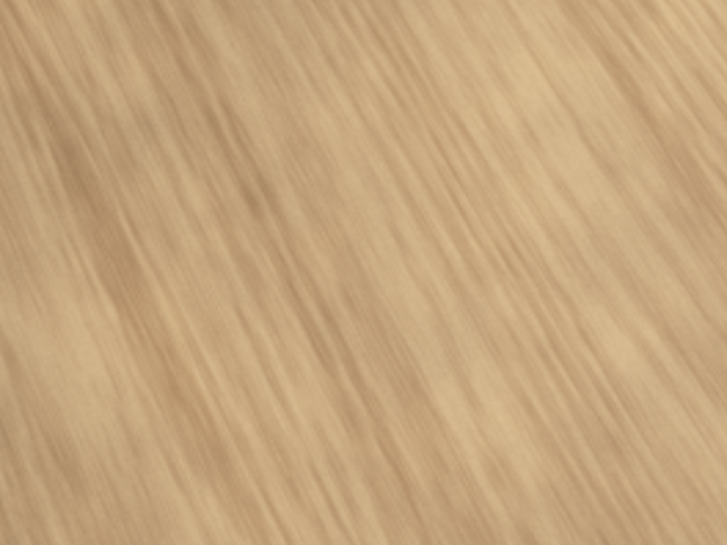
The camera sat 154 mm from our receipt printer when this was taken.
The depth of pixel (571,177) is 196 mm.
